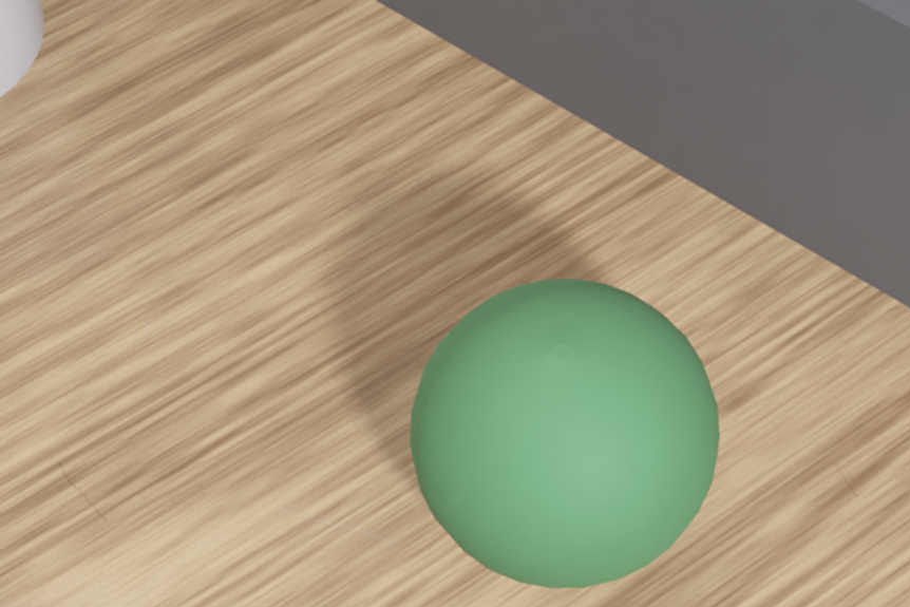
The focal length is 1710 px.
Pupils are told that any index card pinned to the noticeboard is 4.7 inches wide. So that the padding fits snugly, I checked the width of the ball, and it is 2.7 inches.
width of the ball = 2.7 inches
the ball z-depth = 14 inches
